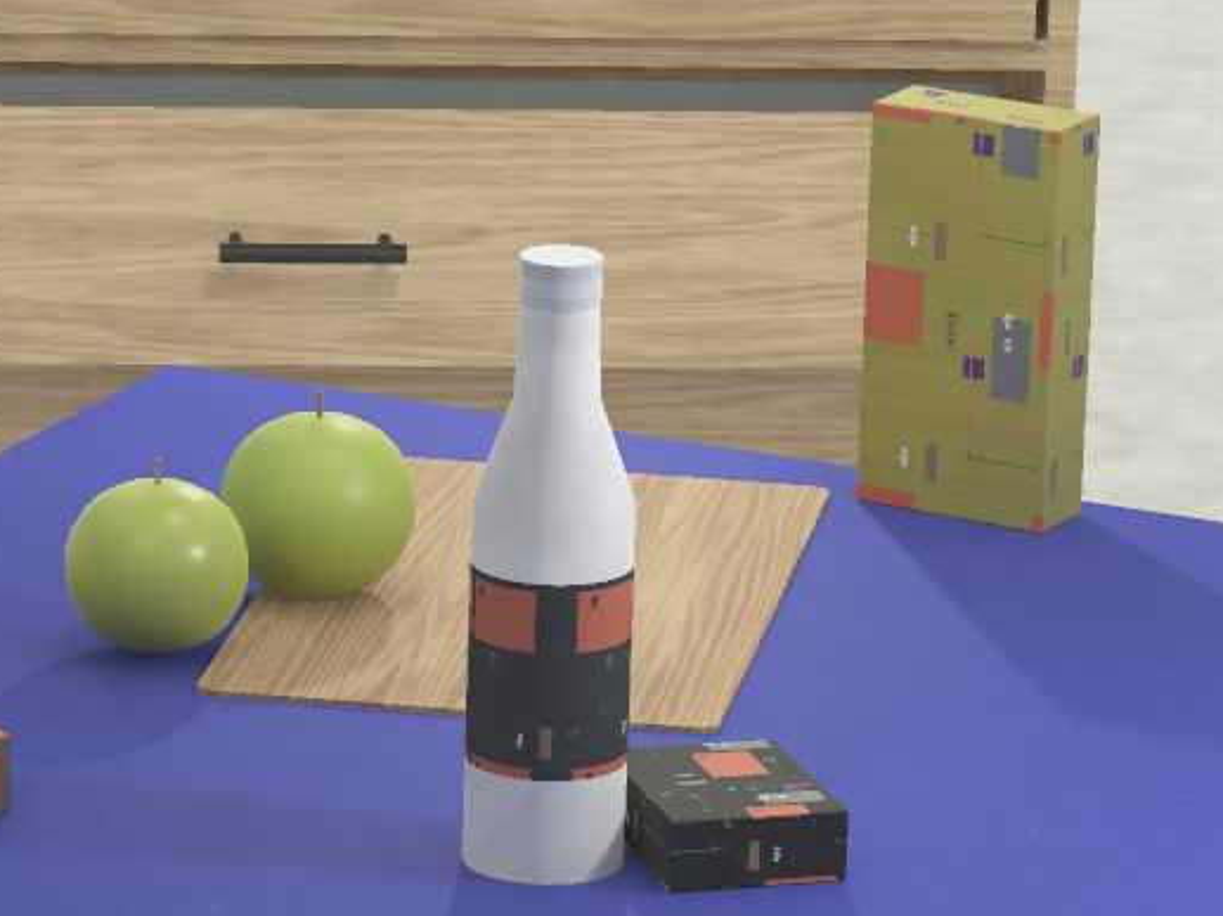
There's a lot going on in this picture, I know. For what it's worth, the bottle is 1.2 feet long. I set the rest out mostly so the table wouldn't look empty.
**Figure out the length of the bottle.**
Along its longest axis, the bottle measures 1.2 feet.

